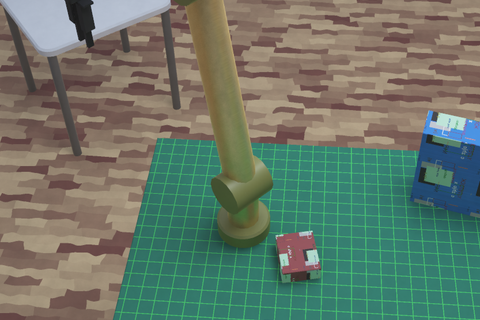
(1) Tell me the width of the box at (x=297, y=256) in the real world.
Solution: I'd estimate 7 cm.
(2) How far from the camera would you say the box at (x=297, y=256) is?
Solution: I'd say 136 cm.
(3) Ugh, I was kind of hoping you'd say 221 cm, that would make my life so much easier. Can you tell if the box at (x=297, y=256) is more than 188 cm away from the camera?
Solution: No
